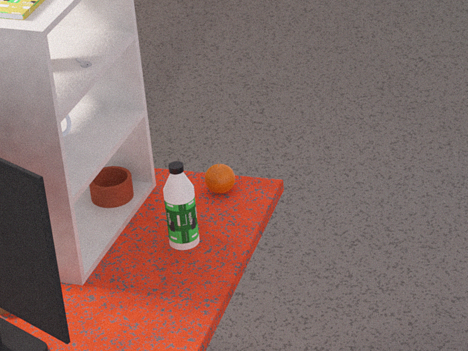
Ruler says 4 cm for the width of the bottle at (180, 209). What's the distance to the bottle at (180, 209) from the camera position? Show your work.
Actual size ≈ 4.0 cm (given)
Edges: (165, 207), (195, 203)
Size in pixels = sqrt((195 - 165)^2 + (207 - 203)^2) = 30 px
Focal length ≈ 1480 px
Depth = focal length * actual size / size in pixels = 1480 * 4.0 / 30 = 197.3 cm
